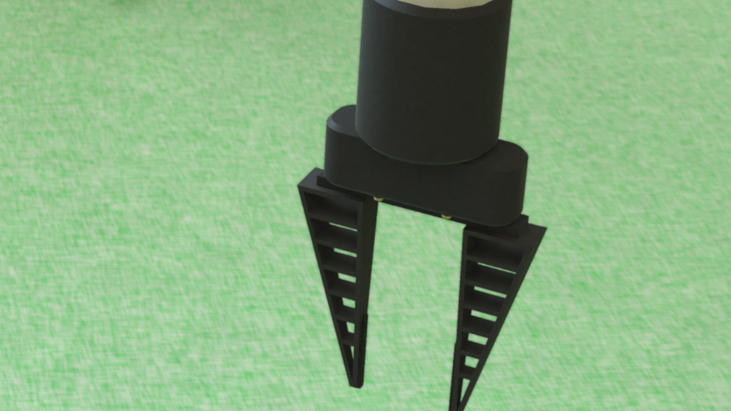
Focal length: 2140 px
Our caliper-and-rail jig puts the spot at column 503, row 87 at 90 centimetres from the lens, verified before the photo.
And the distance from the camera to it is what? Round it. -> 90 centimetres
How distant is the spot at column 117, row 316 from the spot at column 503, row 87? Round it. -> about 165 centimetres
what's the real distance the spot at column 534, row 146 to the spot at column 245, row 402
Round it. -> about 90 centimetres
